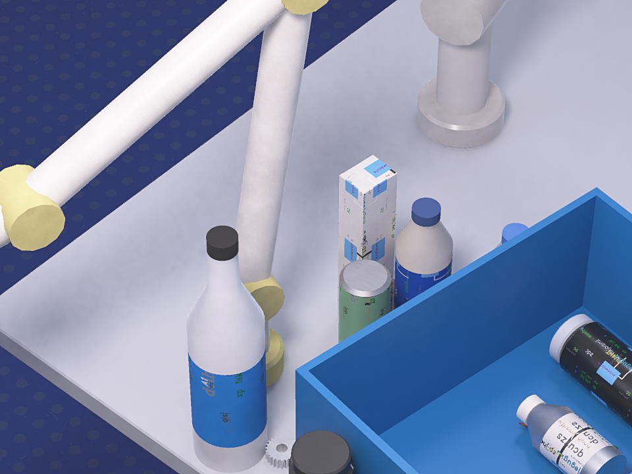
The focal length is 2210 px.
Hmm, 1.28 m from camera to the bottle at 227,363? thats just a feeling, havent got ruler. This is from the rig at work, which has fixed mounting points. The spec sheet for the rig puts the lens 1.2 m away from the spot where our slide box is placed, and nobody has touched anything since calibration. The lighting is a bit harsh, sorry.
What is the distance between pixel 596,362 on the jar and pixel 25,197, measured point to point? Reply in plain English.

The 3D distance between pixel 596,362 on the jar and pixel 25,197 comes to 0.64 m.

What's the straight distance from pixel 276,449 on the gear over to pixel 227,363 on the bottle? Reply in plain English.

The straight-line distance between pixel 276,449 on the gear and pixel 227,363 on the bottle is 0.16 m.

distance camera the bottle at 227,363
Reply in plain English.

The camera is separated from the bottle at 227,363 by 2.12 m.

